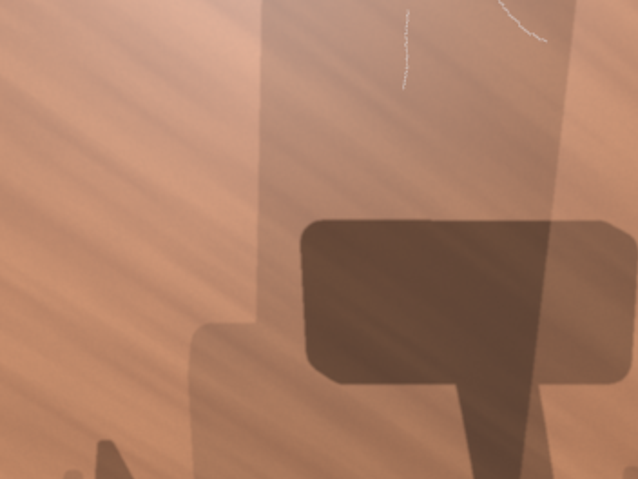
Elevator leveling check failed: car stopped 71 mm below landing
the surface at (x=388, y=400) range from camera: 122 mm
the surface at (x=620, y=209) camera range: 111 mm
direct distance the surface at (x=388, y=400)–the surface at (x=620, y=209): 55 mm
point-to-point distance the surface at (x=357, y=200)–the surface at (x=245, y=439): 51 mm
